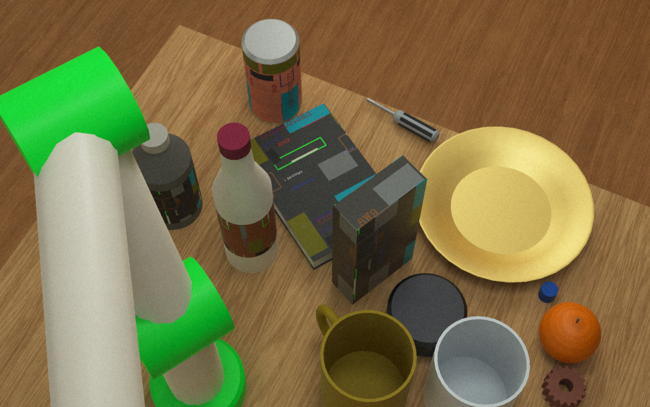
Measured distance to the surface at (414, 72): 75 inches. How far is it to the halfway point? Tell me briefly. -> It works out to 37.5 inches.
